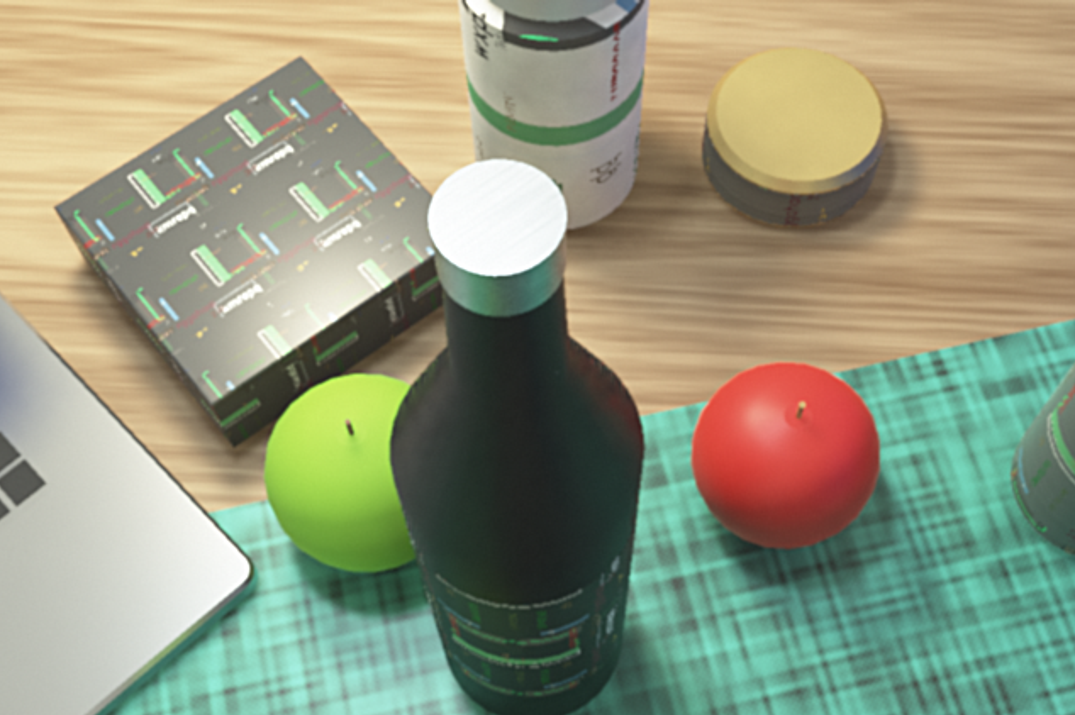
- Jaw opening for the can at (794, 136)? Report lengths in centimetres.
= 8.2
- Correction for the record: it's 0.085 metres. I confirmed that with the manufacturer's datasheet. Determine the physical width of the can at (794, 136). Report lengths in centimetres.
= 8.5
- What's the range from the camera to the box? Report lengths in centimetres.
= 62
